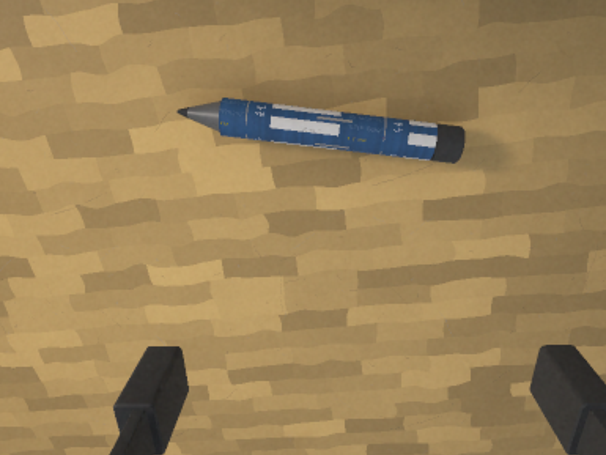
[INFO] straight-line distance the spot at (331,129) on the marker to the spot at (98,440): 26.1 cm
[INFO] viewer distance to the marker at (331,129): 20.5 cm
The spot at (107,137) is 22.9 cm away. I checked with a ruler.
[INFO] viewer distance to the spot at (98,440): 30.8 cm
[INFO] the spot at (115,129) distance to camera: 22.7 cm
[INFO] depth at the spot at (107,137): 22.9 cm
